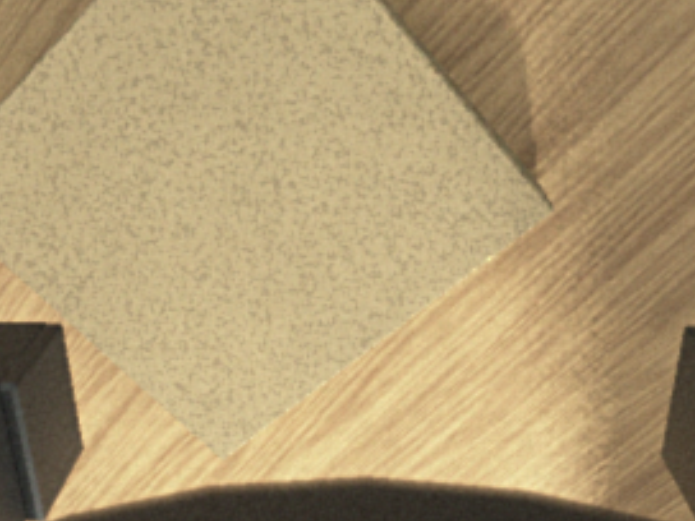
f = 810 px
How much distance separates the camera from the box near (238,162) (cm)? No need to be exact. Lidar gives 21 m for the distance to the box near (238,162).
I think there's been a mix-up: it looks like 21 centimetres, not 21 m.
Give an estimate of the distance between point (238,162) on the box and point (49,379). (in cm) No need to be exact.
13 centimetres
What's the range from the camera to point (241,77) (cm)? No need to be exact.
20 centimetres
